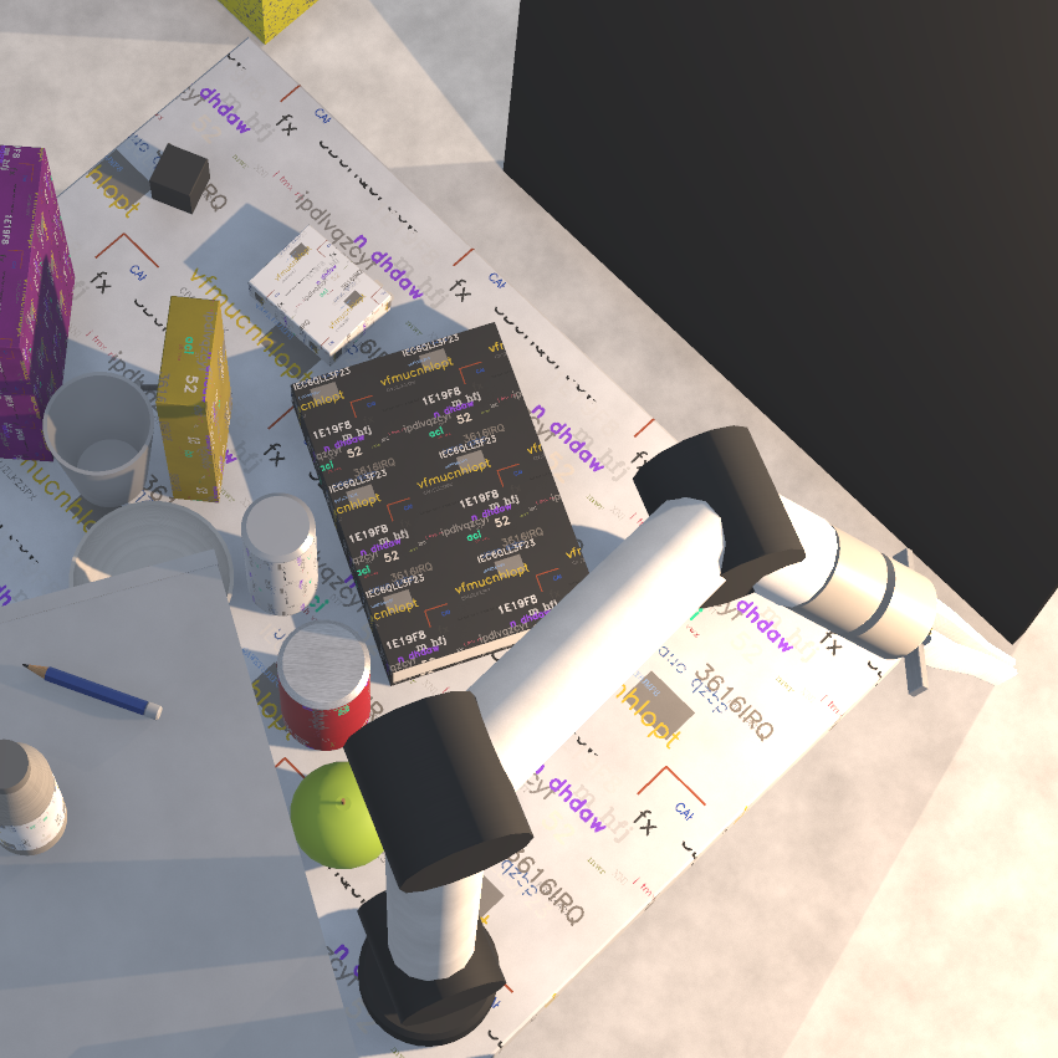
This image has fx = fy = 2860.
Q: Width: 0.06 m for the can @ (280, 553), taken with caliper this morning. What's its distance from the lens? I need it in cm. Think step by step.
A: Actual size: about 6.0 cm (given)
Endpoints: (244, 556), (316, 551)
Size in pixels = sqrt((316 - 244)^2 + (556 - 551)^2) = 72 px
Depth = focal length * actual size / size in pixels = 2860 * 6.0 / 72 = 238.3 cm
